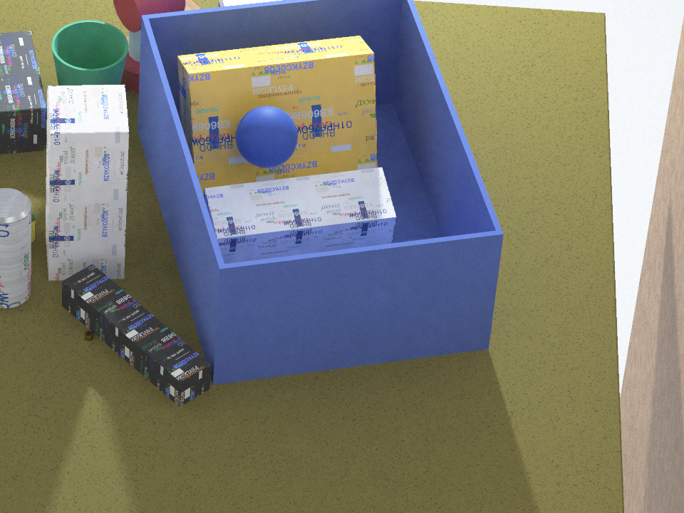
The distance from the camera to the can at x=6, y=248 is 3.92 m.
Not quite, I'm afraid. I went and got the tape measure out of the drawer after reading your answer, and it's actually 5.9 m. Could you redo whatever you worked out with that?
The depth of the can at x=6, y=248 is 5.9 m.
